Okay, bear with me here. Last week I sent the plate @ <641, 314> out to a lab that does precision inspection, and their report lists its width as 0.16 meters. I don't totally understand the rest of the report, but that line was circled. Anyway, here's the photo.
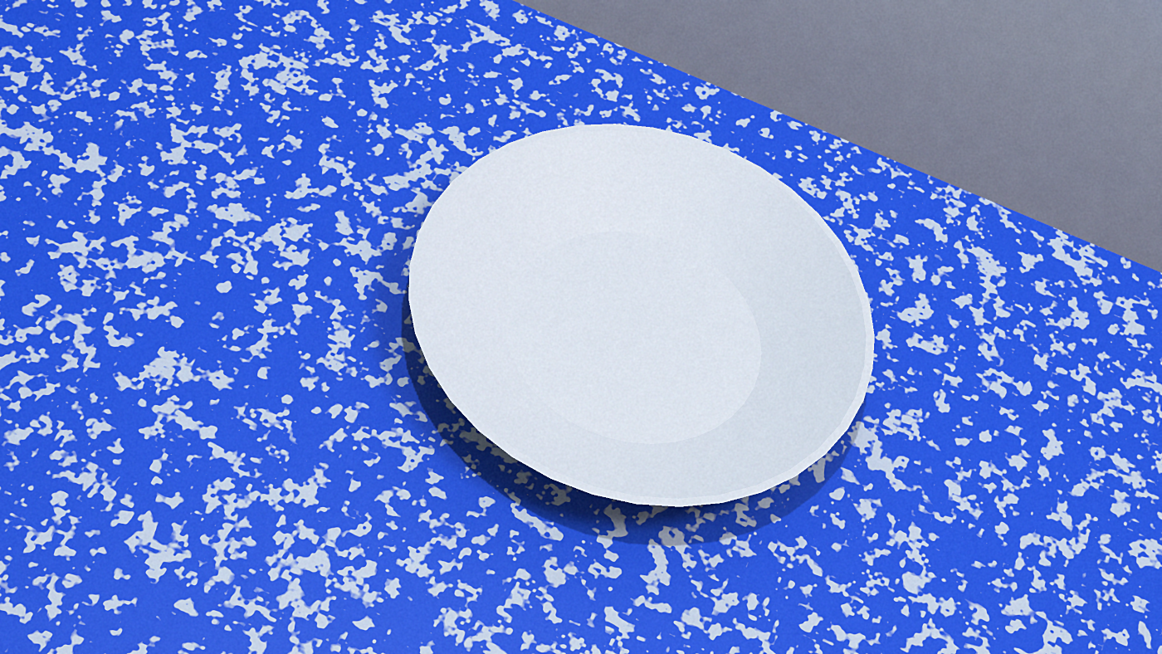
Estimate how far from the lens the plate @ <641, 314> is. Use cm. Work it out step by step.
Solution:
True size ~ 16.0 cm, as given
Opposite edges: (419, 231), (863, 398)
Size in the image = sqrt((863 - 419)**2 + (398 - 231)**2) = 474 px
Focal length ~ 1900 px
Distance from the camera = focal length * true size / size in the image = 1900 * 16.0 / 474 = 64.1 cm
